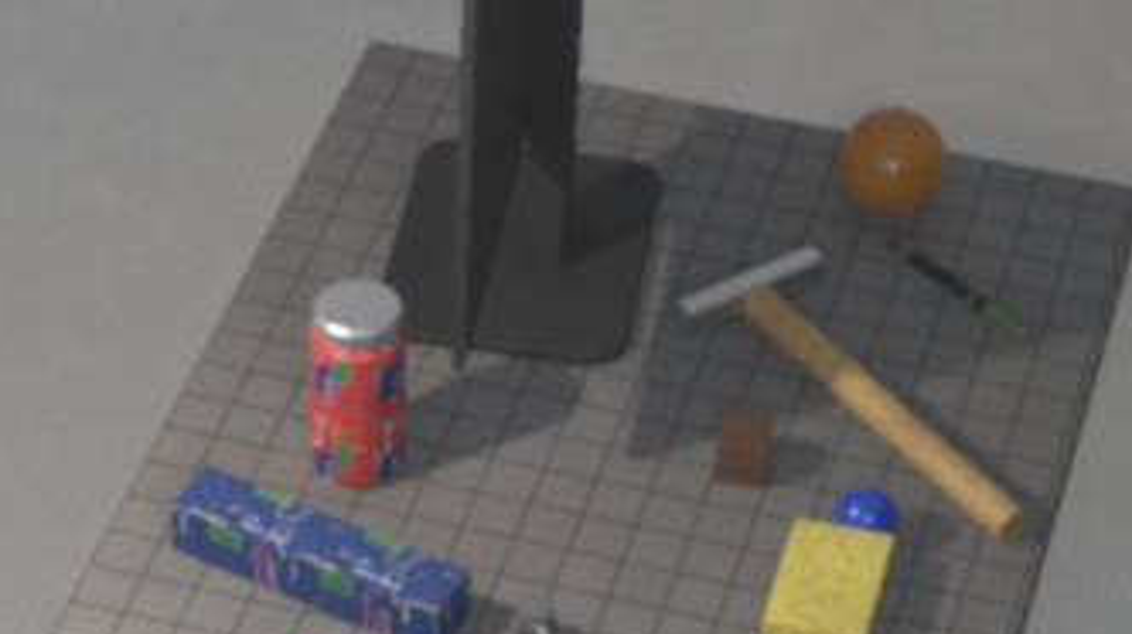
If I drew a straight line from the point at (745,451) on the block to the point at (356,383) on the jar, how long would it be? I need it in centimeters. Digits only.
25
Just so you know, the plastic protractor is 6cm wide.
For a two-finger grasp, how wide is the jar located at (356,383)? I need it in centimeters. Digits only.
6
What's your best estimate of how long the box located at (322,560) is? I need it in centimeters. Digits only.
20
